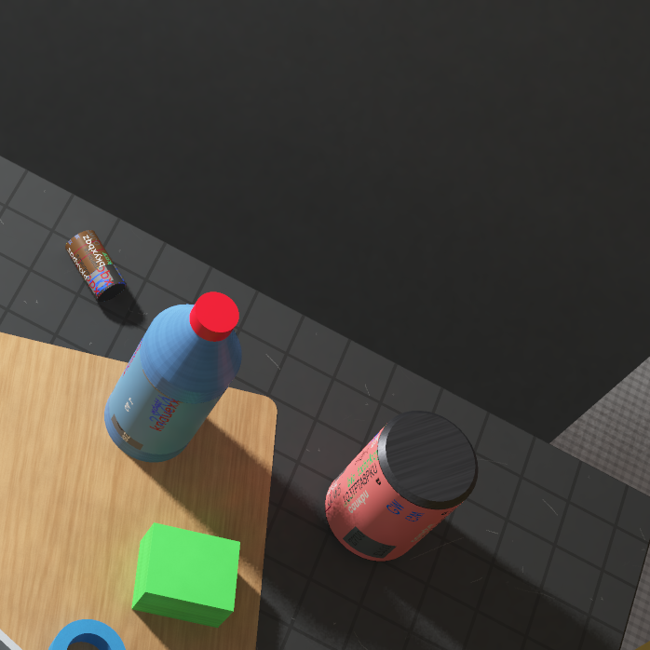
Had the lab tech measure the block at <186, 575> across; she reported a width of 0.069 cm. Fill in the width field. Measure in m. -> About 0.069 metres, going by the photo. Is 0.069 cm a typo?
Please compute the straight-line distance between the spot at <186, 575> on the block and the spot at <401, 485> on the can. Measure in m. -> 0.158 metres
